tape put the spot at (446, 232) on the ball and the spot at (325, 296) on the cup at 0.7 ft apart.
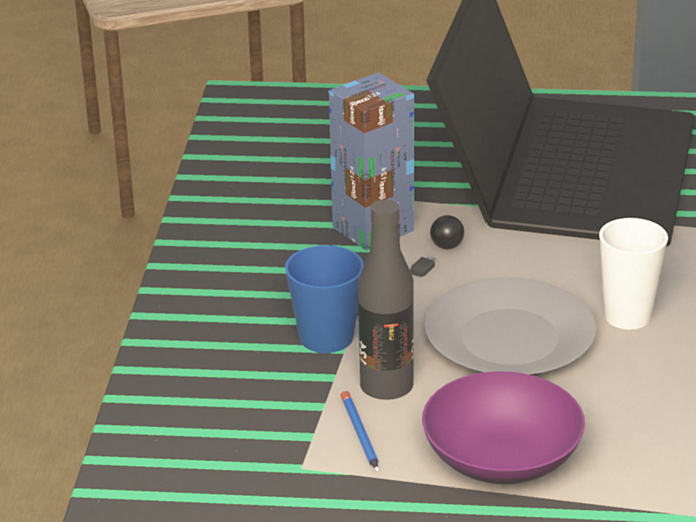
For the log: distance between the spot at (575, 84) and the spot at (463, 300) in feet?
6

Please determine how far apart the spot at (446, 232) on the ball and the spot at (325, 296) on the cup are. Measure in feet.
0.7

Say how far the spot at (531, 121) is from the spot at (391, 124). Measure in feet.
1

